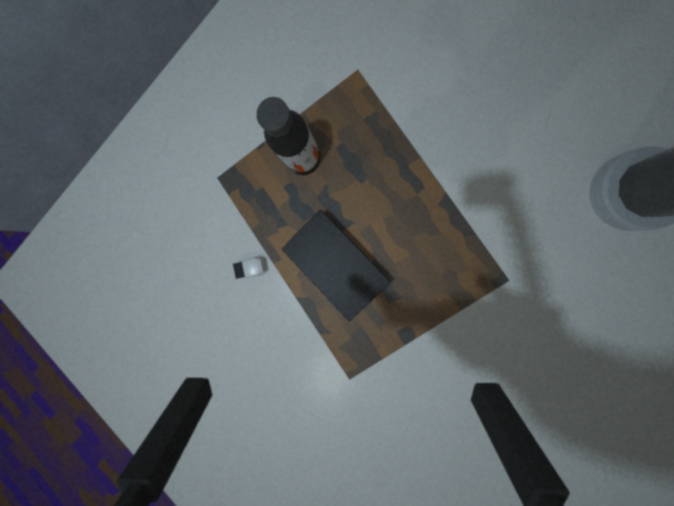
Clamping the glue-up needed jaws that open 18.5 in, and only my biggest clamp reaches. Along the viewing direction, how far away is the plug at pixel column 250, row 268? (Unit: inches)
Looks like 13.4 in.
